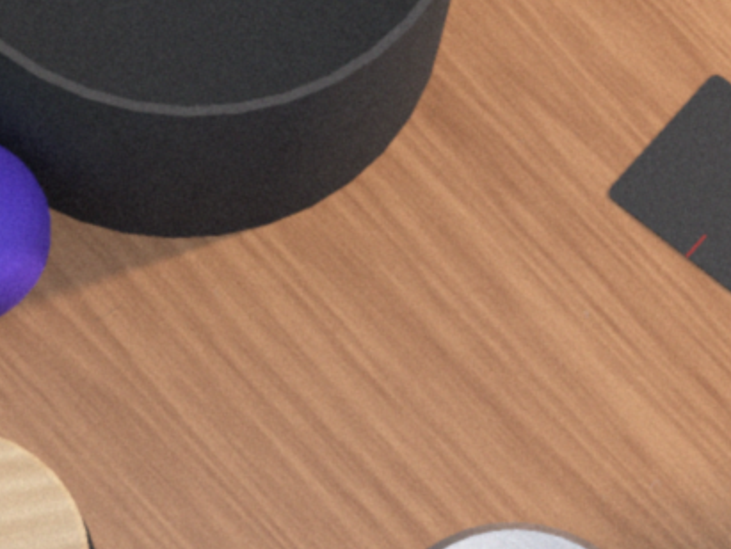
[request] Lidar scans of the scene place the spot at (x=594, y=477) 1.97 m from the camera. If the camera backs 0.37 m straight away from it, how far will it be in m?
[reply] 2.34 m.
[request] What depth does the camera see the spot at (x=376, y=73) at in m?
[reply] About 1.93 m.
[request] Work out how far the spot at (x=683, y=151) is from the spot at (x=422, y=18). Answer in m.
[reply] About 0.12 m.
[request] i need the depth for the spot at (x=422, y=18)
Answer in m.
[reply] About 1.93 m.
